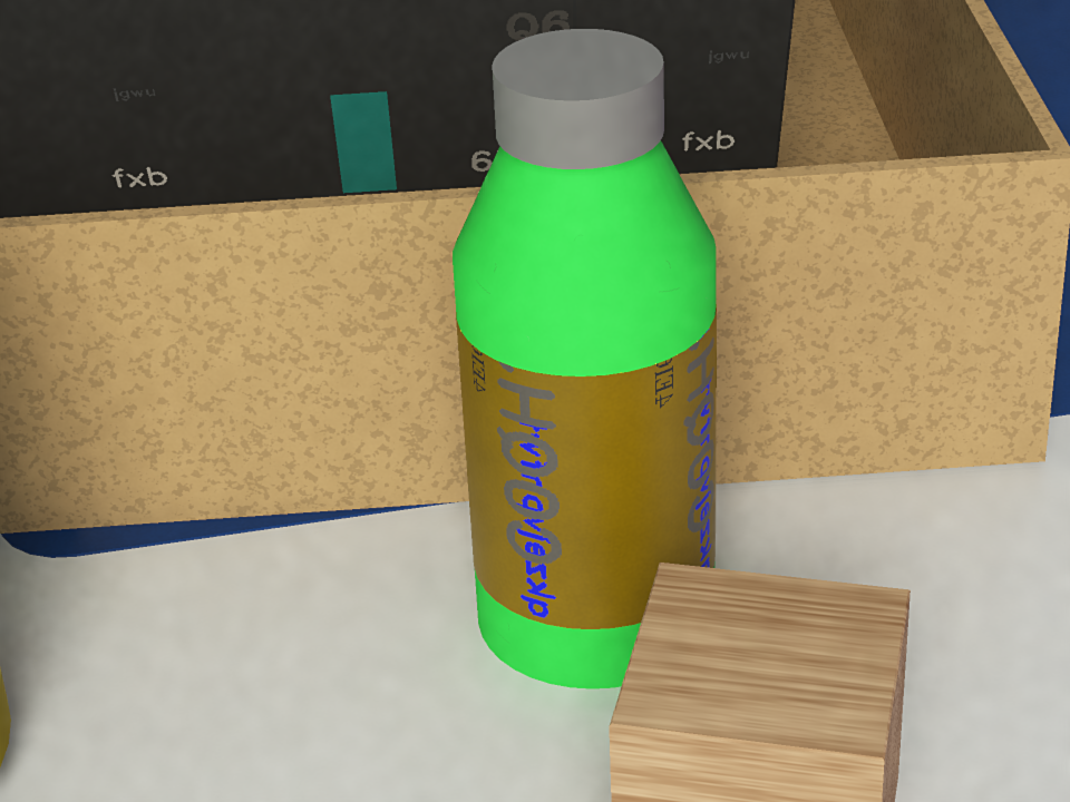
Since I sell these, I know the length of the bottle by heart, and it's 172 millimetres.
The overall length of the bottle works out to 172 millimetres.
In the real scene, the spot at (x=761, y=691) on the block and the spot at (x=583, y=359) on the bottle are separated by 92 millimetres, point to point.
